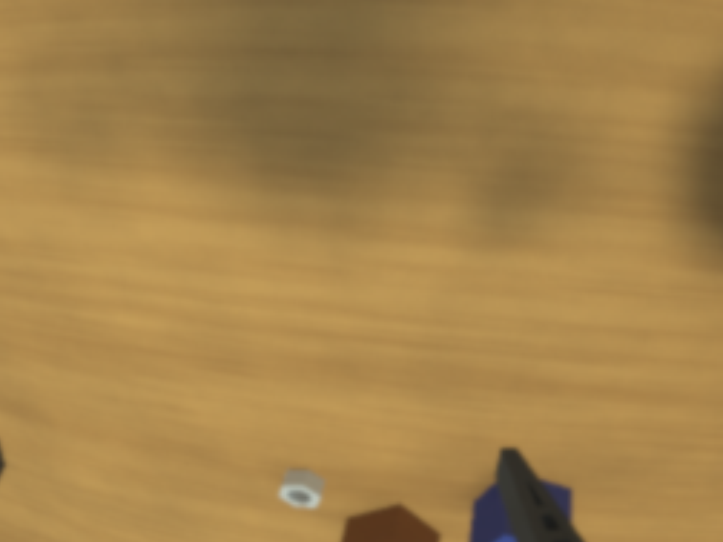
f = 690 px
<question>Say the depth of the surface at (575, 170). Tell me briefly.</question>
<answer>About 6.5 inches from the camera.</answer>
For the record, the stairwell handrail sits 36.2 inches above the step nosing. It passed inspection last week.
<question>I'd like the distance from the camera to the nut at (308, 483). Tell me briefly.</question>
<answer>Maybe 10.6 inches.</answer>
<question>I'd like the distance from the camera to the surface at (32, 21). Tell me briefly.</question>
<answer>Estimated at 6.3 inches.</answer>
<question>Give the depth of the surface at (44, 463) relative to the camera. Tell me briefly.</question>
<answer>About 12.7 inches.</answer>
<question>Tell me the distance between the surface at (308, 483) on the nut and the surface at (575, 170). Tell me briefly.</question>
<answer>~6.6 inches</answer>
